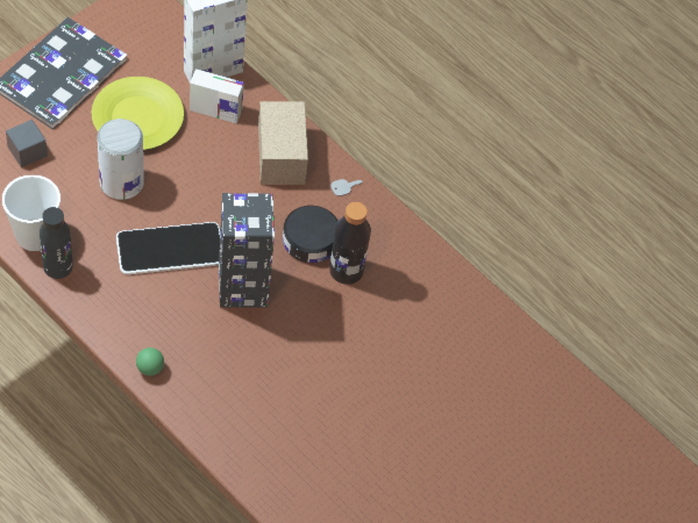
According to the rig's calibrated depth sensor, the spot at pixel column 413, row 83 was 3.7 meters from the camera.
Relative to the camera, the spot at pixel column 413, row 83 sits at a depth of 3.7 meters.
